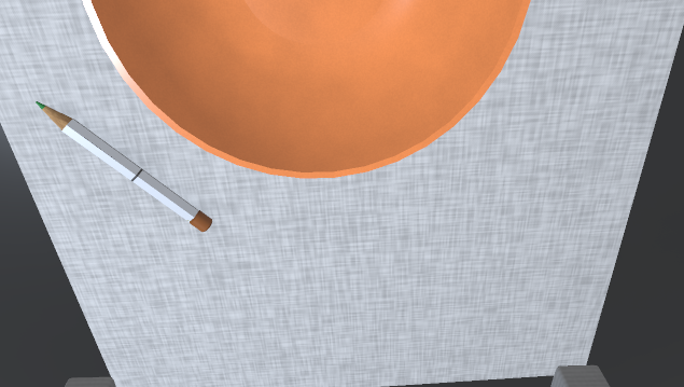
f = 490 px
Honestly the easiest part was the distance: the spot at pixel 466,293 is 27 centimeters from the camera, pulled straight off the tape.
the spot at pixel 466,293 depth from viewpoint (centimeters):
27
